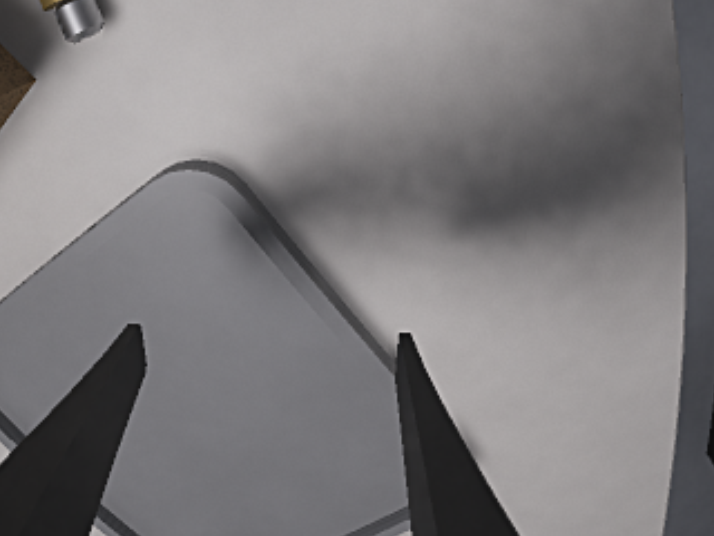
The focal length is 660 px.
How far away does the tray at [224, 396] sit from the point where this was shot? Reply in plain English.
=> Around 0.257 m.
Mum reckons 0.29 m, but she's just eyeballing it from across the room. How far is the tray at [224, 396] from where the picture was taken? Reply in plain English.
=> 0.257 m from the camera.
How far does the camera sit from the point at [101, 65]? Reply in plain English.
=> Somewhere near 0.201 m.
